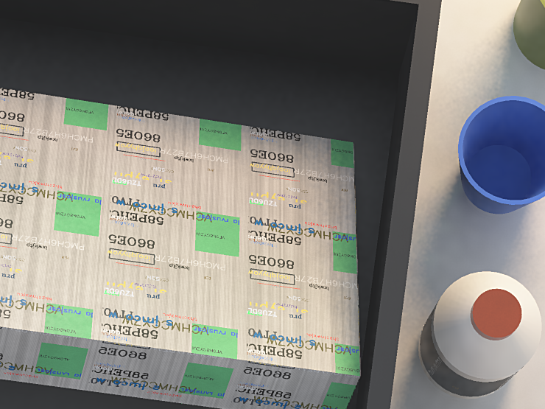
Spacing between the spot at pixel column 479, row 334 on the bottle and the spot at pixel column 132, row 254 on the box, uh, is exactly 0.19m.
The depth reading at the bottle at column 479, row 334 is 1.1m.
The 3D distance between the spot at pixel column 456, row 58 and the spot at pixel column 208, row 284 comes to 0.24m.
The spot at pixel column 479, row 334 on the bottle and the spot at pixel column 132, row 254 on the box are 0.19m apart.
